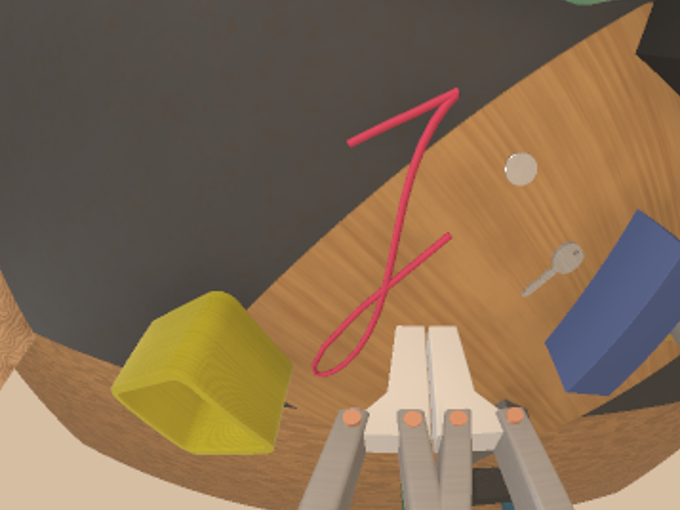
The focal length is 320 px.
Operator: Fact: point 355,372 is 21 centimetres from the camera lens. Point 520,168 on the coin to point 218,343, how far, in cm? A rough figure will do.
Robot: roughly 17 centimetres
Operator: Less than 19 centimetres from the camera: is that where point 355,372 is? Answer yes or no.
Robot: no
